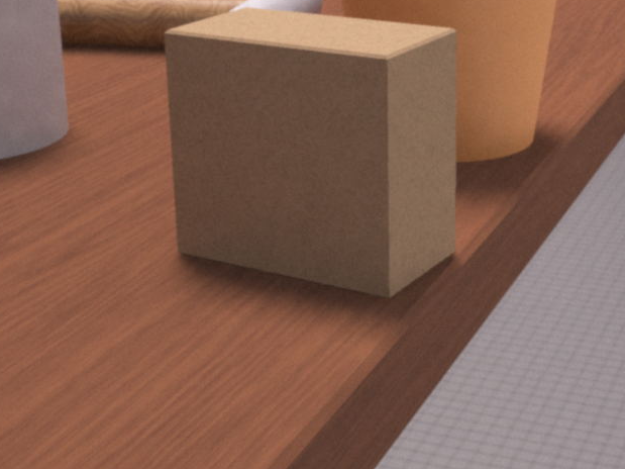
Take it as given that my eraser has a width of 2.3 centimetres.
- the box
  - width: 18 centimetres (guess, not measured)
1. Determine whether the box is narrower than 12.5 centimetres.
Yes
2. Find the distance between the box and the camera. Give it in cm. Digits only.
33.4
